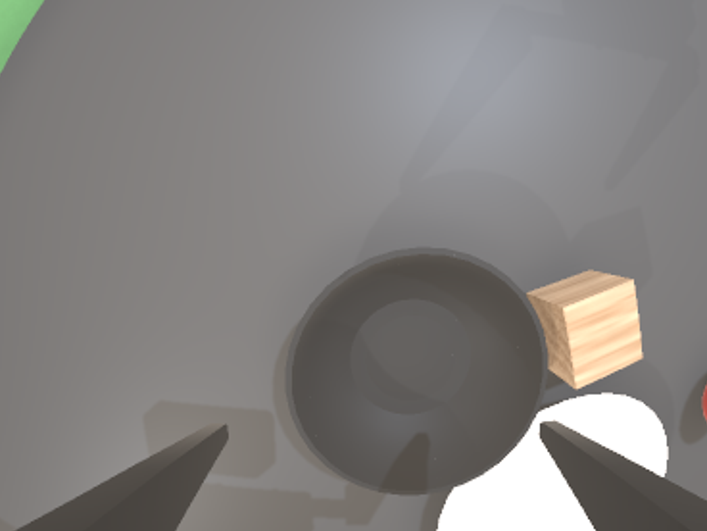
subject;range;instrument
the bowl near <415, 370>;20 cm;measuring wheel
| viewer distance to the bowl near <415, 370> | 20 cm |
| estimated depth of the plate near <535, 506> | 21 cm |
